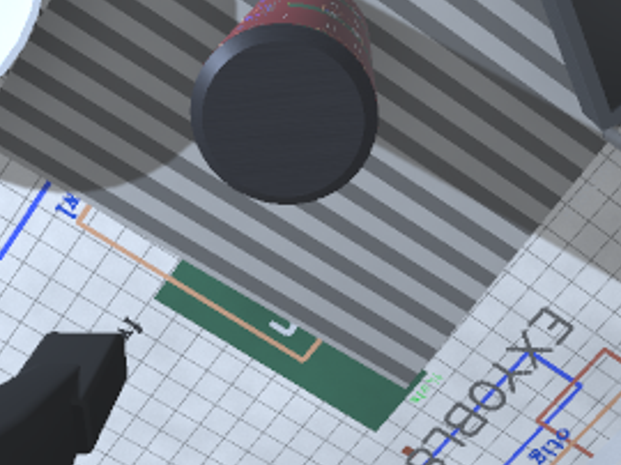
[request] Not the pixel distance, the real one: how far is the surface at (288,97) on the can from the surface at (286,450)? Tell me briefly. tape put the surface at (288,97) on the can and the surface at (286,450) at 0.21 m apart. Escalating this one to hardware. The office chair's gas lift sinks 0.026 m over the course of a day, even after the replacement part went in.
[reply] 0.21 m
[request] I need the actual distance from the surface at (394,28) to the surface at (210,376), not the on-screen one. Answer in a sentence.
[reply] It comes to 0.159 m.
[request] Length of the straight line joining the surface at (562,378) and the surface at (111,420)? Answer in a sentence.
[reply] I get 0.188 m.
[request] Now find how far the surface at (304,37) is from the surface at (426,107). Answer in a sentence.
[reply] I get 0.12 m.
